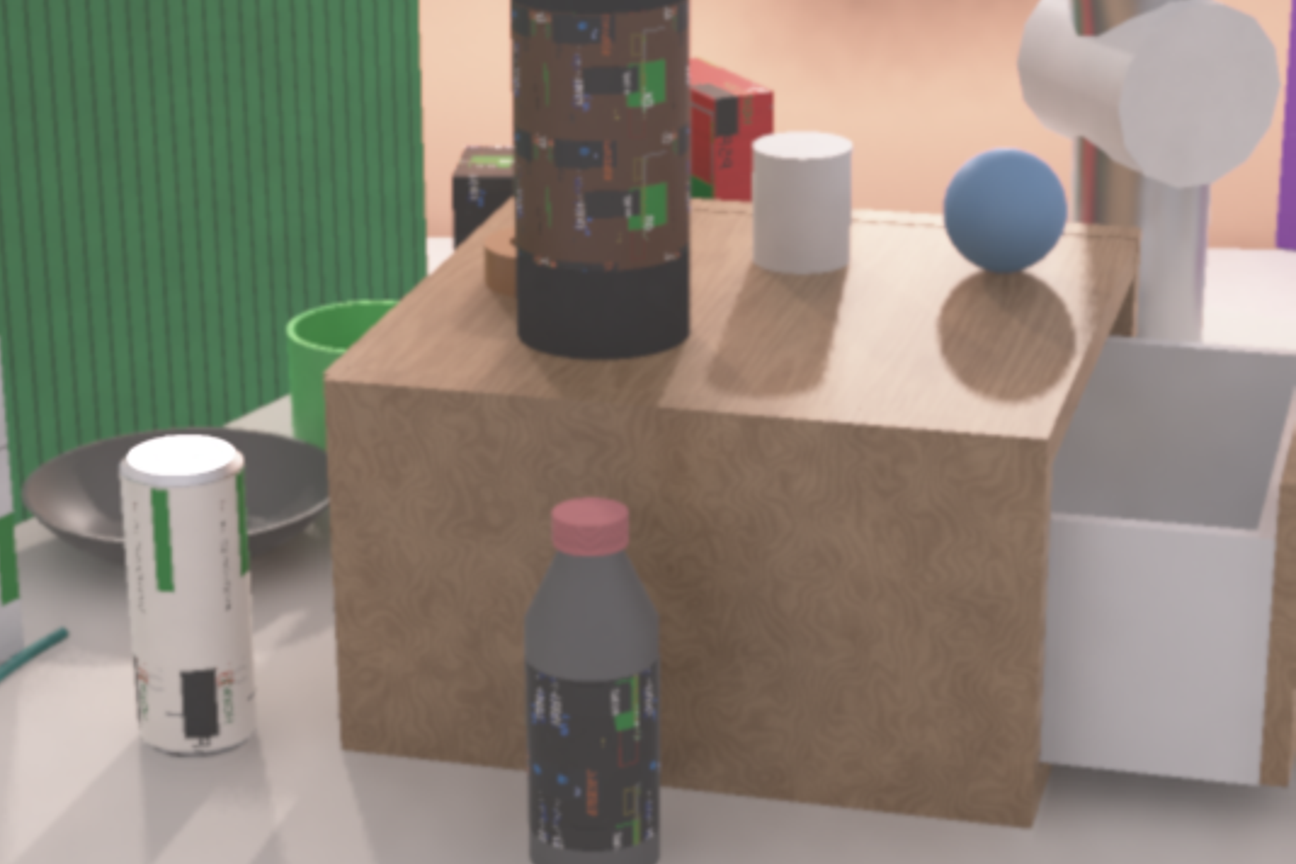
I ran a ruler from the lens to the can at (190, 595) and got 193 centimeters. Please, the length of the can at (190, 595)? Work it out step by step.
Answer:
Distance ≈ 193.0 cm (from the question)
Opposite edges: (179, 437), (202, 757)
Apparent size = √((202 − 179)² + (757 − 437)²) = 321 px
Focal length ≈ 3320 px
Actual size = distance × apparent size ÷ focal length = 193.0 × 321 ÷ 3320 = 18.7 cm
